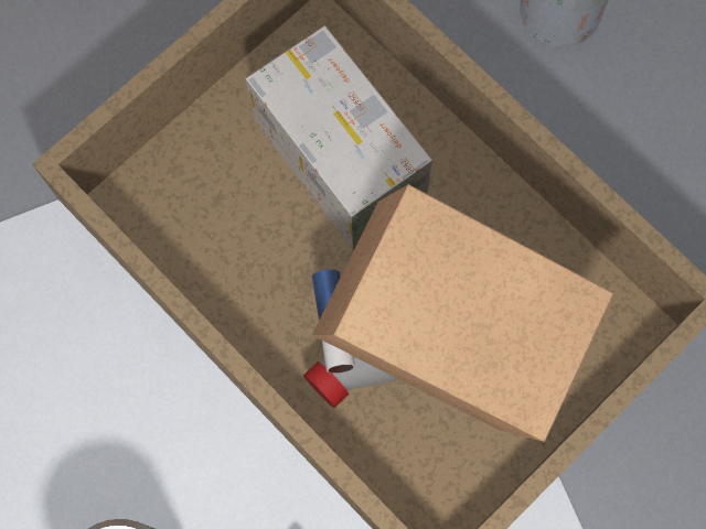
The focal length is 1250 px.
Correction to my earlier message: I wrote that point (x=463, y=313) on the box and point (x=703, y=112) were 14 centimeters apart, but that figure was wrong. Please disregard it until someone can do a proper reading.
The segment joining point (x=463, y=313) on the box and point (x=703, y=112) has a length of 30.8 centimeters.
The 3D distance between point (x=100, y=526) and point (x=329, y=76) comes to 32.3 centimeters.
